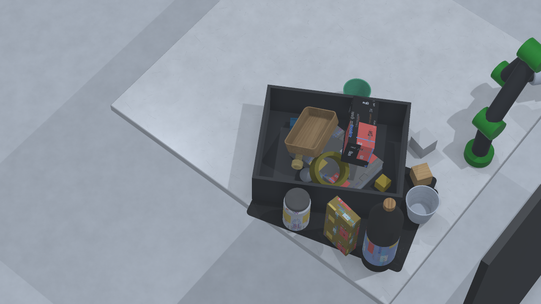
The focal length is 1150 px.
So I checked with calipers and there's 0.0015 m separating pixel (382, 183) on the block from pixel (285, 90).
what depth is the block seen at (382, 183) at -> around 3.14 m
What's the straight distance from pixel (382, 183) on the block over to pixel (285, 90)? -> I think there's been a mix-up: it looks like 0.37 m, not 0.0015 m.
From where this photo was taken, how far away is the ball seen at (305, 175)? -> around 3.14 m
